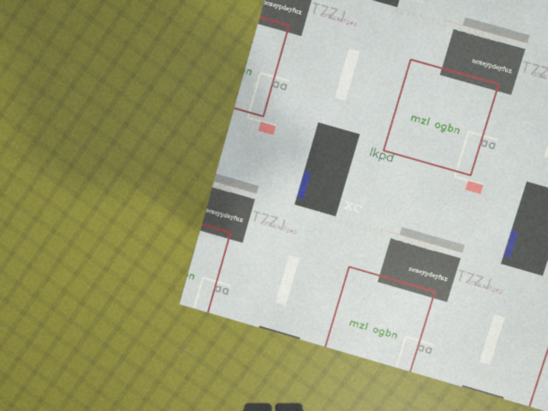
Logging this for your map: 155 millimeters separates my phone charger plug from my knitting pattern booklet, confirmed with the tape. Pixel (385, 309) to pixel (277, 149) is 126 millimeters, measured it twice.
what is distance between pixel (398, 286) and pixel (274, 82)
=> Roughly 155 millimeters
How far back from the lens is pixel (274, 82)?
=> Roughly 277 millimeters
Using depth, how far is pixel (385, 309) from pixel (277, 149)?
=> 126 millimeters
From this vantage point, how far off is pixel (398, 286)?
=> Roughly 280 millimeters
